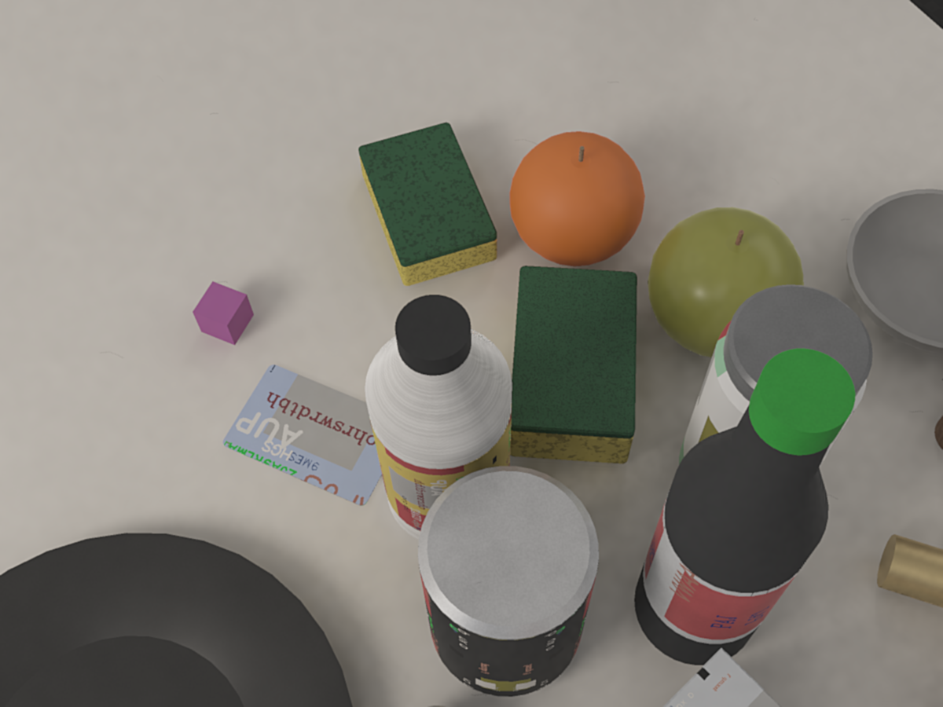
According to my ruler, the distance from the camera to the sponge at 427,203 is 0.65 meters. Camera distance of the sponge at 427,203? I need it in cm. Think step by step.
Depth ≈ 65.0 cm (given)
There's nothing to calculate: the depth is 65.0 cm.
